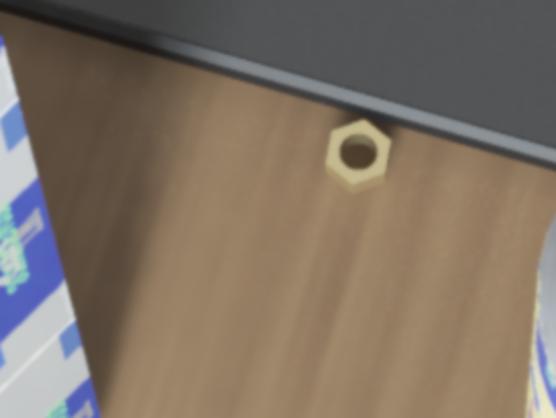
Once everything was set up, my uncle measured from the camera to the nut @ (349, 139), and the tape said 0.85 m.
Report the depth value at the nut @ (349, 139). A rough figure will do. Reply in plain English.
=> 0.85 m, as you mentioned.
